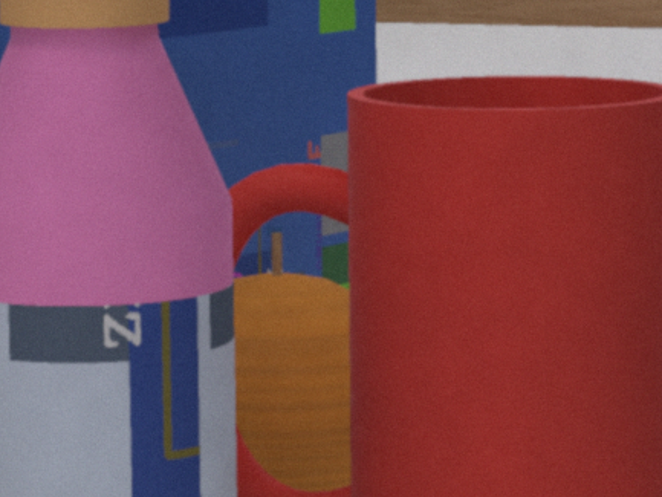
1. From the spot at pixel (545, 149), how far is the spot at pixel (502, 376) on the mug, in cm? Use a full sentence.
A straight line from the spot at pixel (502, 376) on the mug to the spot at pixel (545, 149) would be 4.5 cm long.
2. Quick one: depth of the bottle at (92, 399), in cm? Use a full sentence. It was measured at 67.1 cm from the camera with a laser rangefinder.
The camera is separated from the bottle at (92, 399) by 67.1 cm.
